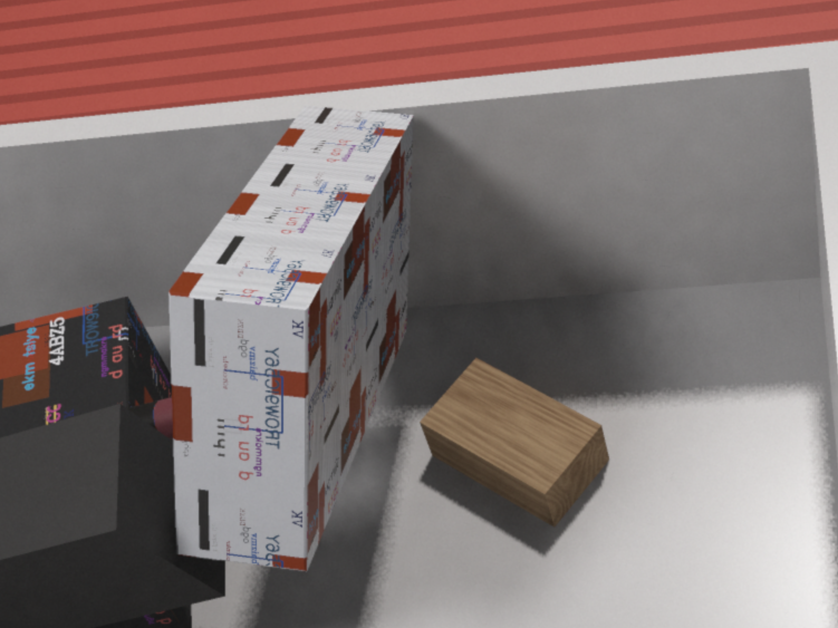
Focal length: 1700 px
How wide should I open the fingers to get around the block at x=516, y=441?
~4 cm

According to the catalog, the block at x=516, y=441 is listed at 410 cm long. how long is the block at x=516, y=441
I think there's been a mix-up: it looks like 6.5 cm, not 410 cm.

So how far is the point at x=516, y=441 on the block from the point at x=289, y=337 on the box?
~17.6 cm

